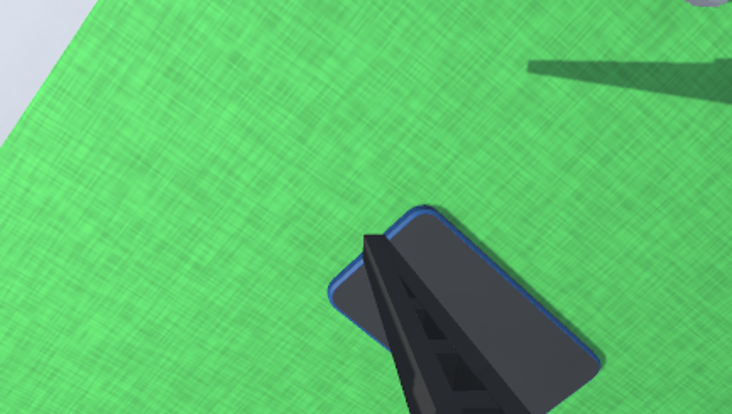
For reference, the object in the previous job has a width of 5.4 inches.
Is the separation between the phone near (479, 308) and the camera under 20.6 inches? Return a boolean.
True
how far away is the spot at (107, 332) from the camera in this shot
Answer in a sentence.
The distance from the camera to the spot at (107, 332) is 14.3 inches.
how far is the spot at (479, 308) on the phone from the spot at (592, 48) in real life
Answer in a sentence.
Measured point to point, the spot at (479, 308) on the phone and the spot at (592, 48) are 5.8 inches apart.
